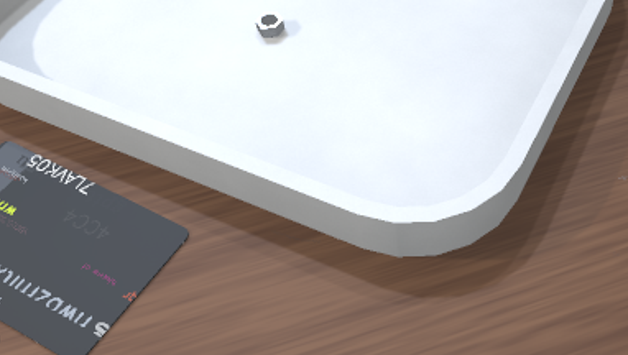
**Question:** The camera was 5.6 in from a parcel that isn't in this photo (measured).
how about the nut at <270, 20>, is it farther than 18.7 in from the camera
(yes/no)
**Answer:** no

